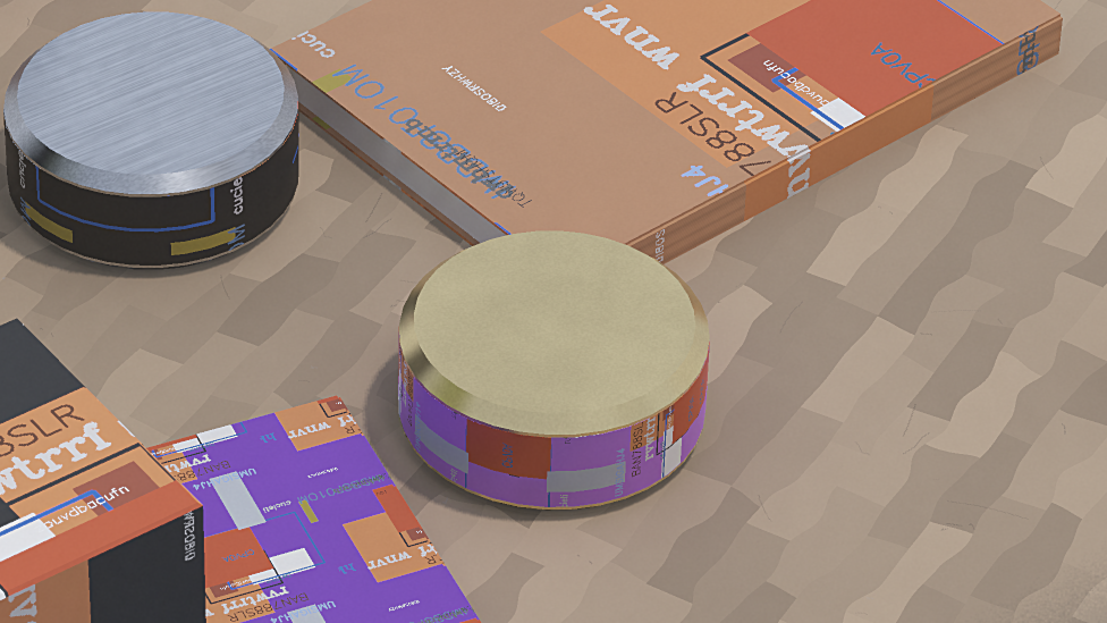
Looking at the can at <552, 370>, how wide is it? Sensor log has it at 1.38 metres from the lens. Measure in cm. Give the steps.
Distance from the camera ≈ 138.0 cm (given)
Edges: (398, 370), (707, 370)
Apparent size = 707 - 398 = 309 px
Focal length ≈ 4780 px
Real size = distance from the camera * apparent size / focal length = 138.0 * 309 / 4780 = 8.9 cm
